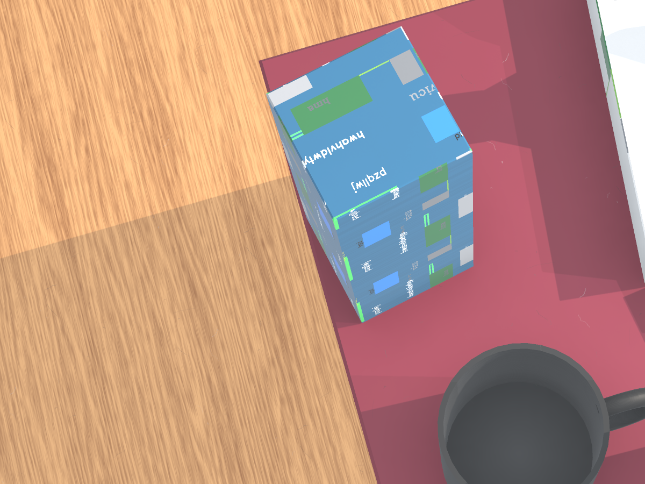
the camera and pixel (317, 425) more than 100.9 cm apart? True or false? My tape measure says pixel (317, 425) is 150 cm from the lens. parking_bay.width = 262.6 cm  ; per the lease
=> True
